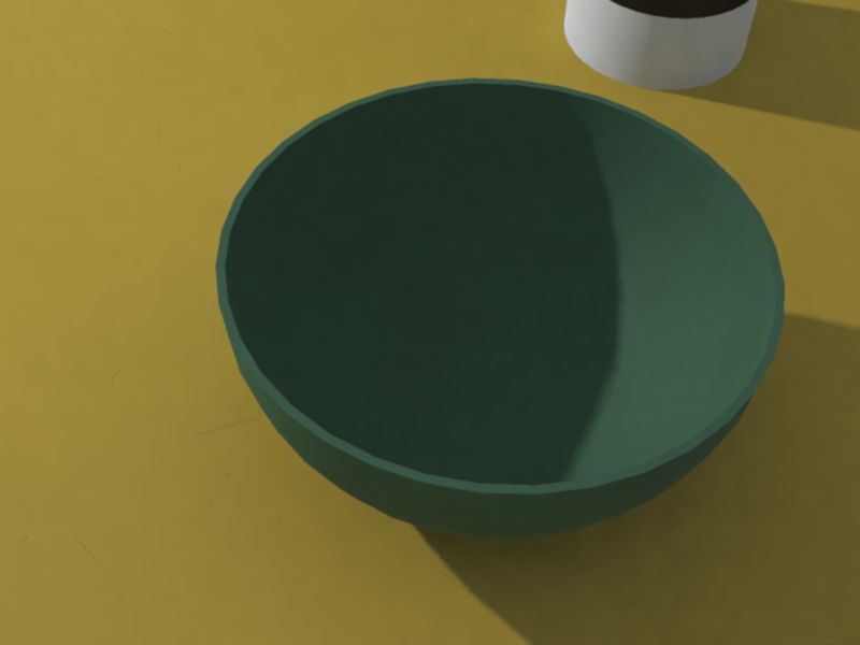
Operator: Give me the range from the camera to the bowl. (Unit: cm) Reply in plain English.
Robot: The bowl sits 51.4 cm from the camera.
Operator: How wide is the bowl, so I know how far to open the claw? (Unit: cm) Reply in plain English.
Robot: Measured across, the bowl comes to 18.1 cm.
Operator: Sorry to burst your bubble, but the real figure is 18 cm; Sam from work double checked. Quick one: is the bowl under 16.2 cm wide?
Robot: No
